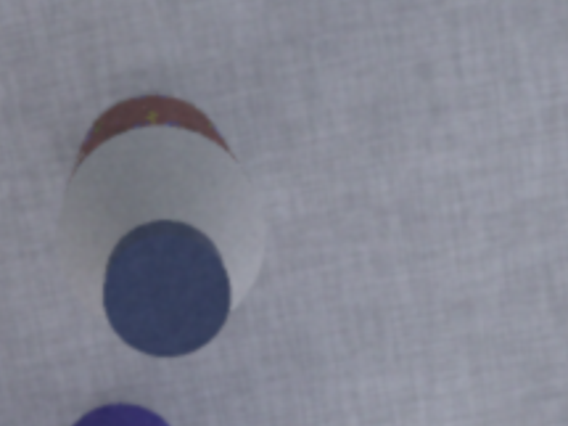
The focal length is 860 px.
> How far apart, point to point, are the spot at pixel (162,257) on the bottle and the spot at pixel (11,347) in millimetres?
193 mm.
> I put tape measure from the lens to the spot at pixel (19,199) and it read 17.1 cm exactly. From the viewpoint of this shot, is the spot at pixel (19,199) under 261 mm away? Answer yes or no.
Yes.
